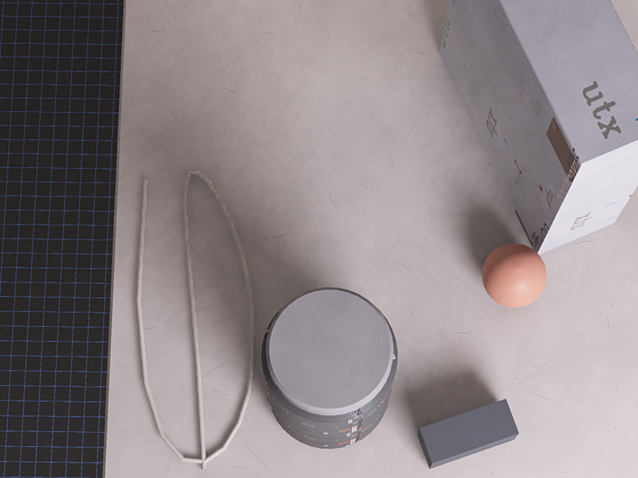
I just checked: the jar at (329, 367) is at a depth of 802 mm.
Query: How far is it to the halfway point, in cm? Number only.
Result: 40.1
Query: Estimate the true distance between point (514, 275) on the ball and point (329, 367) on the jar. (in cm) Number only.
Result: 13.8
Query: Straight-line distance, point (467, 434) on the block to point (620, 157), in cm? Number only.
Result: 17.7
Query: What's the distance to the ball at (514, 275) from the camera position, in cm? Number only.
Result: 89.3
